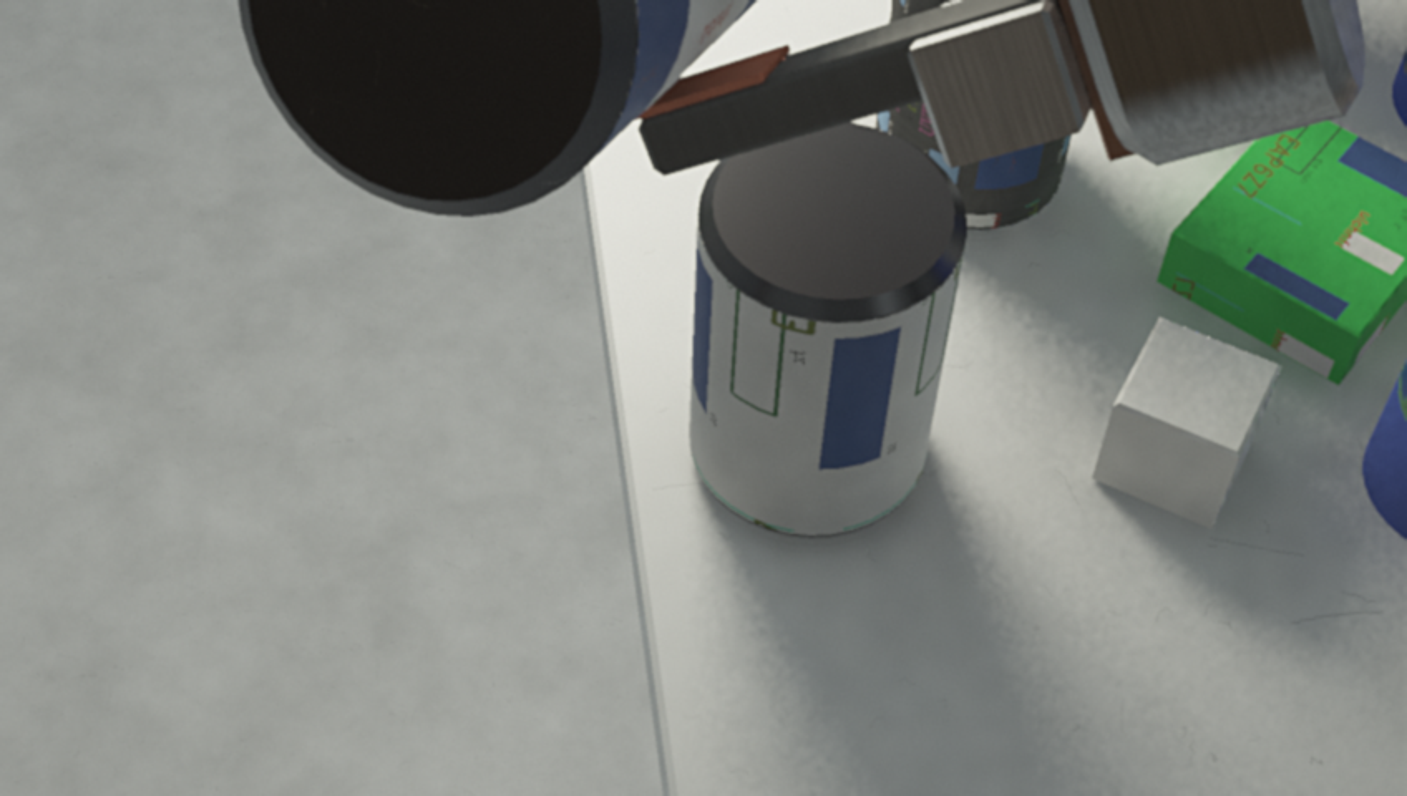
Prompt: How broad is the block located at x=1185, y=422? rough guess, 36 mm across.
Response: 40 mm

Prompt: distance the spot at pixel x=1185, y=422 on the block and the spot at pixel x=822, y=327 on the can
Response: 130 mm

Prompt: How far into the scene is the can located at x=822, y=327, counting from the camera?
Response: 565 mm

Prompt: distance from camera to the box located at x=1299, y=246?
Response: 691 mm

